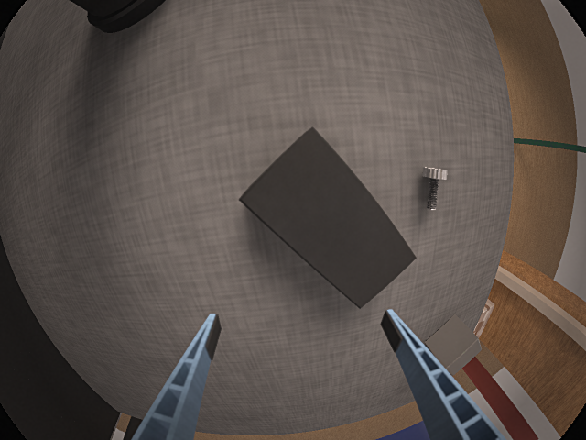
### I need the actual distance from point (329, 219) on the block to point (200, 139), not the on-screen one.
The distance is about 3.7 inches.

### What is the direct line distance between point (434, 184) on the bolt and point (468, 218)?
About 2.9 inches apart.

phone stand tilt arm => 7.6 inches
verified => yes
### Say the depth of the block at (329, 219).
Estimated at 4.3 inches.

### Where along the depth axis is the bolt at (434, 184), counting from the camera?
That's 5.2 inches.

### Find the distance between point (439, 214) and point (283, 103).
Around 5.9 inches.

